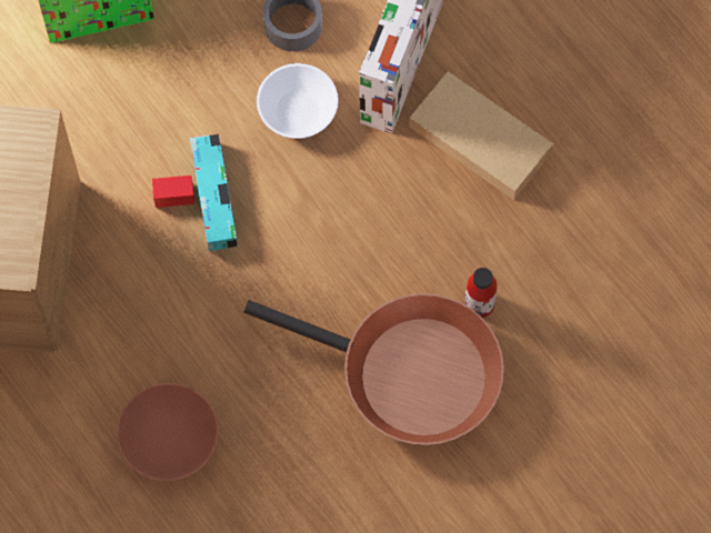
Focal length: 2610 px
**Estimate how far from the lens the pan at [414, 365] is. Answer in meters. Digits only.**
3.98

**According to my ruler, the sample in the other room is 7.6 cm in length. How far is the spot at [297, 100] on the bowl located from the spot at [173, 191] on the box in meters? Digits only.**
0.26

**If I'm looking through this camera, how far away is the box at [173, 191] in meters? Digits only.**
4.04

